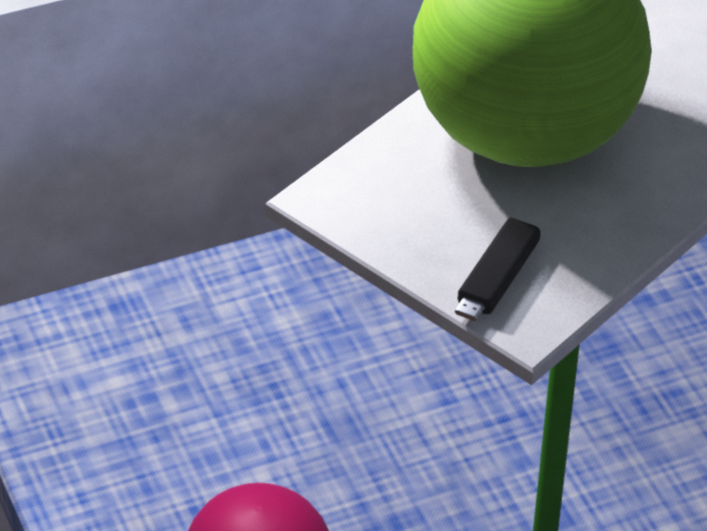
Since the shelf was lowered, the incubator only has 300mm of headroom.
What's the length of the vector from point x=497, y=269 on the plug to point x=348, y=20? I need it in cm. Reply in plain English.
Roughly 53.6 cm in a straight line.

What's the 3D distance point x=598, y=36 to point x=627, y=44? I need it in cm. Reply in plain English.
Looks like 1.3 cm.

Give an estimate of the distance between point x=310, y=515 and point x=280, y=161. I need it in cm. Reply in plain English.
About 34.3 cm.

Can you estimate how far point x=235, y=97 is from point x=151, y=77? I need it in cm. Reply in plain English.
~5.5 cm

